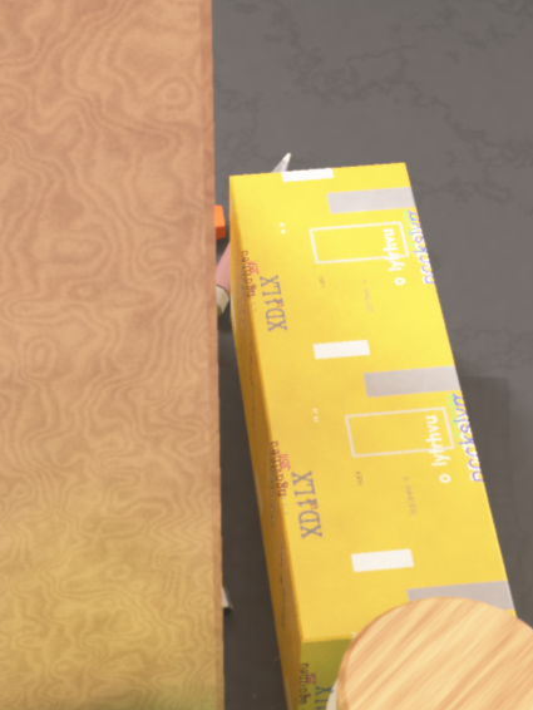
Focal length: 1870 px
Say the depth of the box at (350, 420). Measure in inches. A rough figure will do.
24 in

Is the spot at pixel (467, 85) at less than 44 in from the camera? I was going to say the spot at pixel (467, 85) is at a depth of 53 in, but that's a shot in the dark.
yes

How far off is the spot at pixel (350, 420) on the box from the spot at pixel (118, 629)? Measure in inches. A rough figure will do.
6 in

